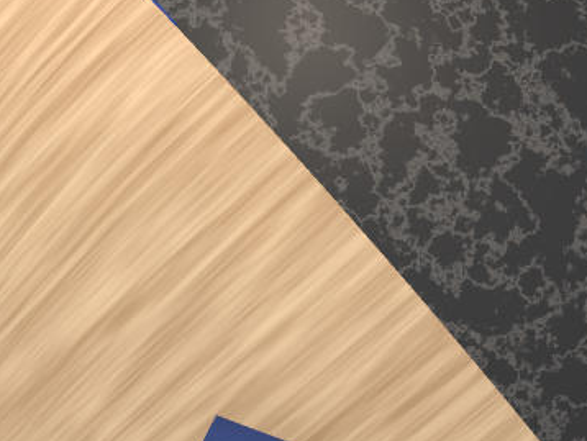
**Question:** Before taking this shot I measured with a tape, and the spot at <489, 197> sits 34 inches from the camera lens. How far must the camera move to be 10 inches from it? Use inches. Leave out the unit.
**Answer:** 24

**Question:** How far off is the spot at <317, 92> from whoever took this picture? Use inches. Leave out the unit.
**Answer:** 34.4

